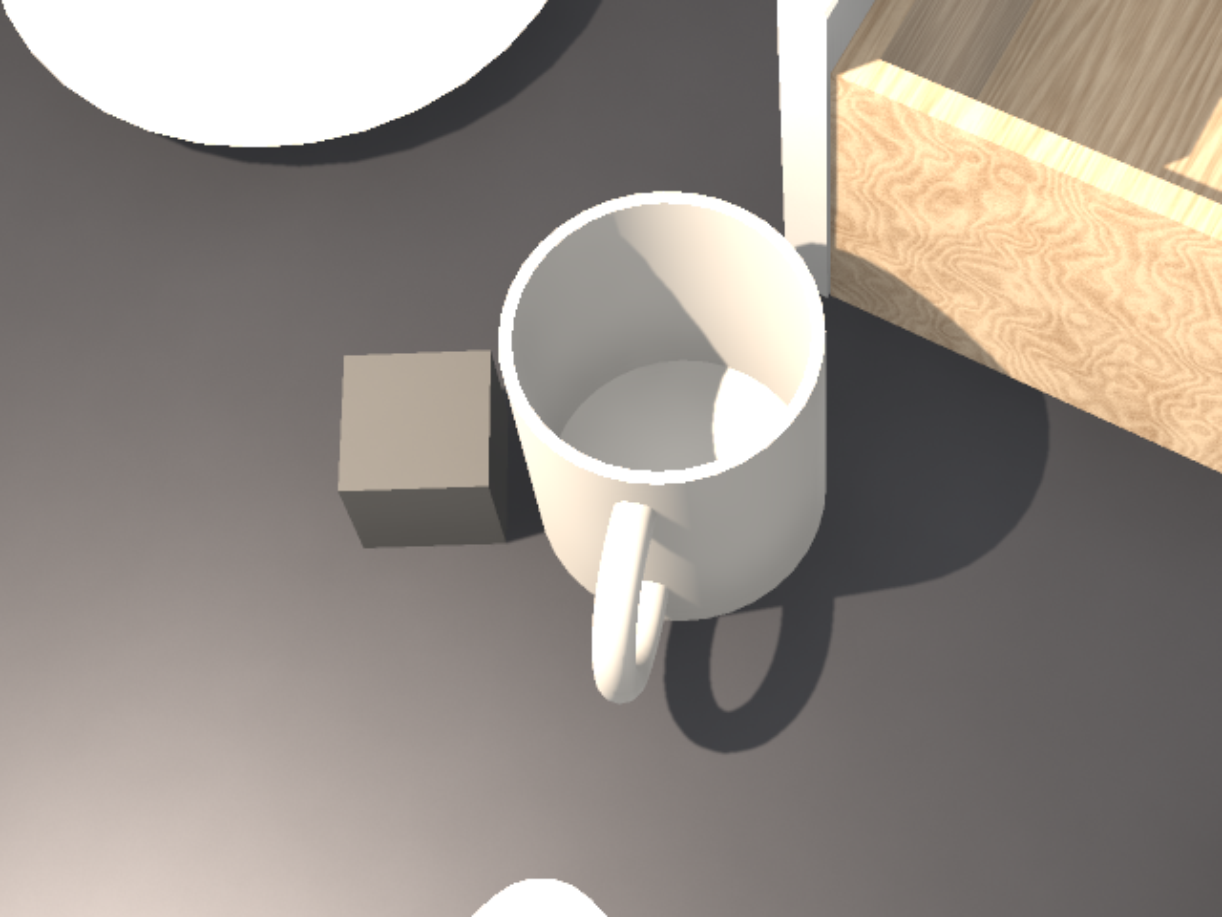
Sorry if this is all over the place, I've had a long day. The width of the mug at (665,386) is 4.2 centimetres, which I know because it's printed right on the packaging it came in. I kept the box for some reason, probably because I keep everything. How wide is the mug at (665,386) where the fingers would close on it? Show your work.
True size = 4.2 cm (as stated)
So the width is 4.2 cm.
